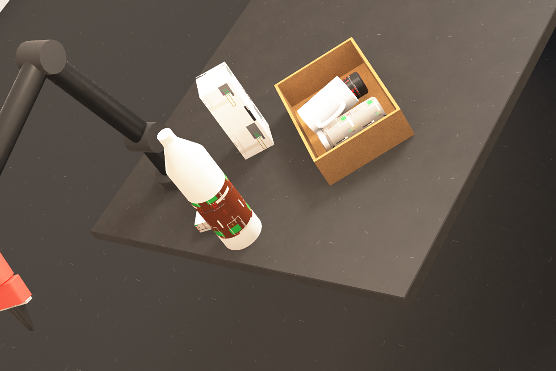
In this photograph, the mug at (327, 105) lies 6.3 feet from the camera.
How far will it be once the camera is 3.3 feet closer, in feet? 3
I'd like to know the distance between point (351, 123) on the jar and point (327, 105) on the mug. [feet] 0.2
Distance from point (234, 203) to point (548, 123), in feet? 3.8
